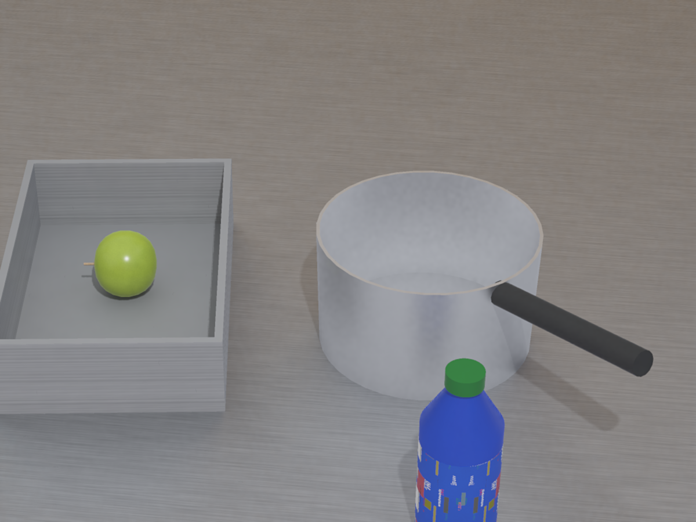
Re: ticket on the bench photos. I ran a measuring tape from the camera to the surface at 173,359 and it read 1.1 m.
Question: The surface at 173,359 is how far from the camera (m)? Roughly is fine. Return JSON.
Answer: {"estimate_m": 1.1}

